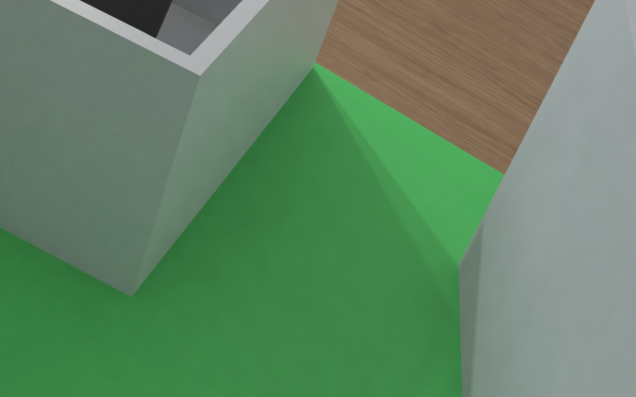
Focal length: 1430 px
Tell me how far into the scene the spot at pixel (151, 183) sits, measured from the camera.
approx. 79.4 cm
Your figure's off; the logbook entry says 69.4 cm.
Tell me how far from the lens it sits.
69.4 cm
